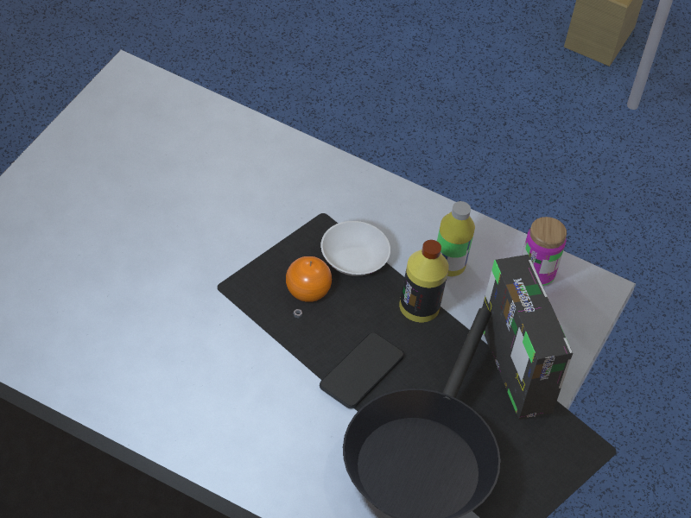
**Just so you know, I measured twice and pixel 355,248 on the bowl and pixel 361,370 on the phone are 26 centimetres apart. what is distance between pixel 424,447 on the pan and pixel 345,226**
About 44 centimetres

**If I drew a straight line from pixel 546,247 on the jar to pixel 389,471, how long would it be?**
About 48 centimetres

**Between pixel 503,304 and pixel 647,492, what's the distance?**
About 93 centimetres

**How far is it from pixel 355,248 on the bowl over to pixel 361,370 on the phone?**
26 centimetres

